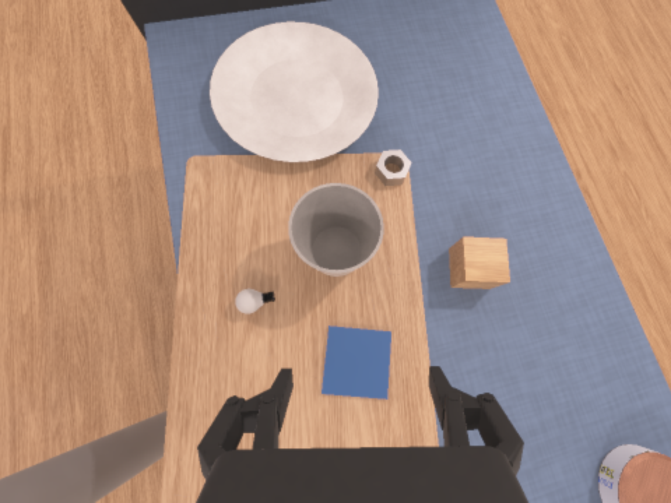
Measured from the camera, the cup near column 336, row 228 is 40.6 cm away.
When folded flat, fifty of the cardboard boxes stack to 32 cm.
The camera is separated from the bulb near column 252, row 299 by 36.4 cm.
